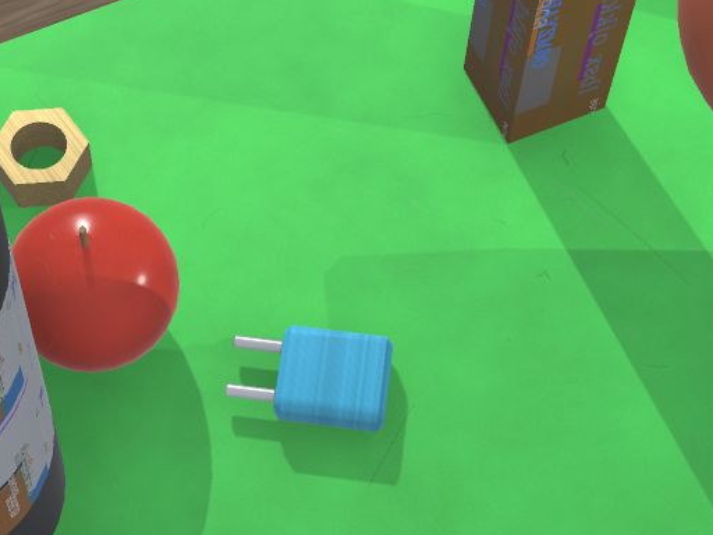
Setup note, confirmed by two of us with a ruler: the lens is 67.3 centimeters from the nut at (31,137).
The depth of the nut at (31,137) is 67.3 centimeters.
